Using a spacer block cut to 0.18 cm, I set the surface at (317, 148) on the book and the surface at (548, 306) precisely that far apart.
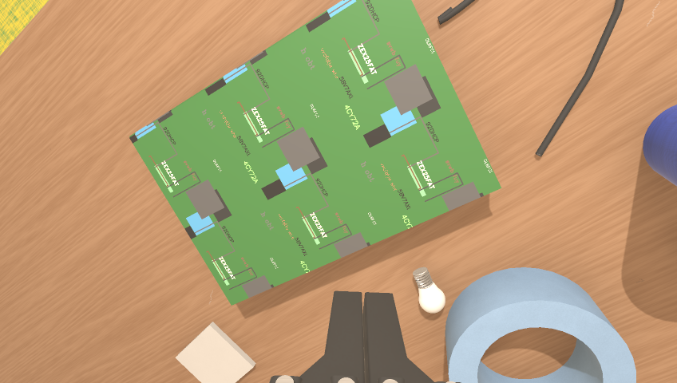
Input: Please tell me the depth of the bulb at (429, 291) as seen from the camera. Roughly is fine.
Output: 0.31m
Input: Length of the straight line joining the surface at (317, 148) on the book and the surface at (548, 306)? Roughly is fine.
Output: It looks closer to 0.18m, so I'd double-check that 0.18 cm.
